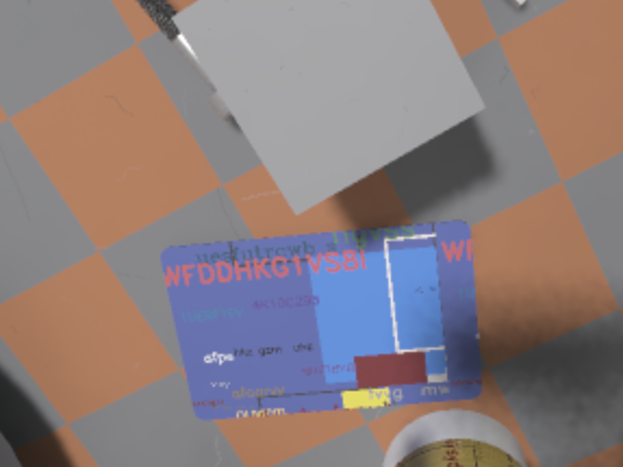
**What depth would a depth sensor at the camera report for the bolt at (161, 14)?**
The camera is 15 centimetres from the bolt at (161, 14).

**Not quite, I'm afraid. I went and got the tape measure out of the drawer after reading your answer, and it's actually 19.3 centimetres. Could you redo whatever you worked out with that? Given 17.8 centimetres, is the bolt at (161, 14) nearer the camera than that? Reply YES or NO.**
NO.

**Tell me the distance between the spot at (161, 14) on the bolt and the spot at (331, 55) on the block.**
It comes to 7.3 centimetres.

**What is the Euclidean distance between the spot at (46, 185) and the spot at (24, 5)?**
5.8 centimetres

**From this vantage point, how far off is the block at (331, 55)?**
The depth is 14.4 centimetres.

